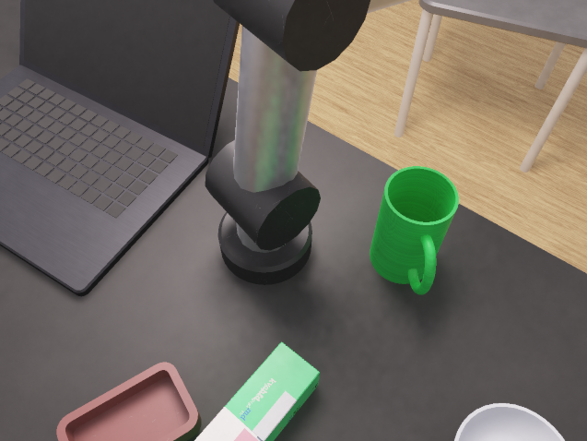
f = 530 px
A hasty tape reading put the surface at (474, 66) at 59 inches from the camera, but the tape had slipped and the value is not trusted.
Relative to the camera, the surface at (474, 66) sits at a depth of 71.3 inches.
